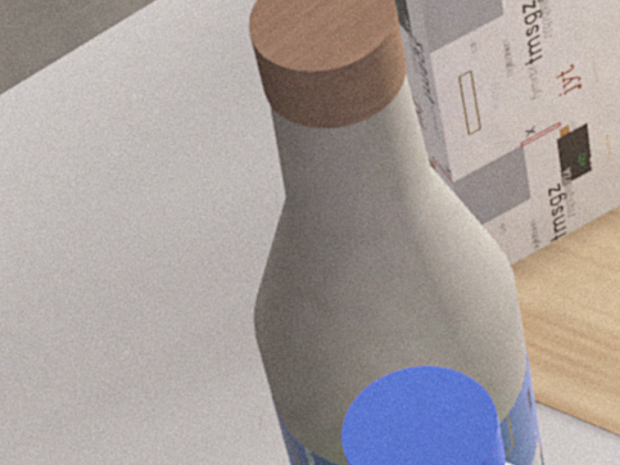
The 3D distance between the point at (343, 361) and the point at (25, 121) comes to 12 inches.
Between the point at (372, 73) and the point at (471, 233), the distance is 3 inches.
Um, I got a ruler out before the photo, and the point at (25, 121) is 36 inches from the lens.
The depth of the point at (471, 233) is 25 inches.
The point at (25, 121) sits 36 inches from the camera.
